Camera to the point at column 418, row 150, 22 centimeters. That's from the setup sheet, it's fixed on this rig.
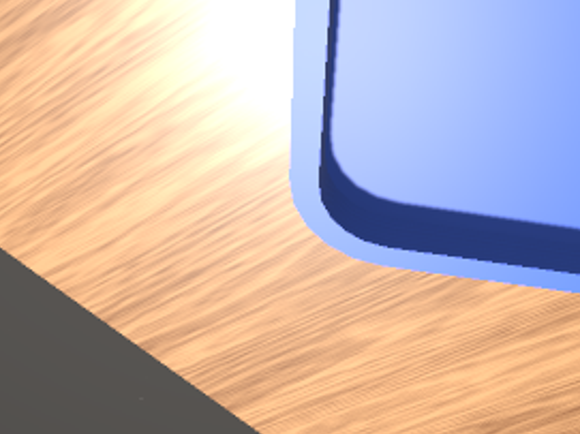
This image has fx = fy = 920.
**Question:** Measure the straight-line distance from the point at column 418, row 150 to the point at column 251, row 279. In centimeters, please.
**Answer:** 7

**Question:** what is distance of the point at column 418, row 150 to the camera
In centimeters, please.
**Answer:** 22

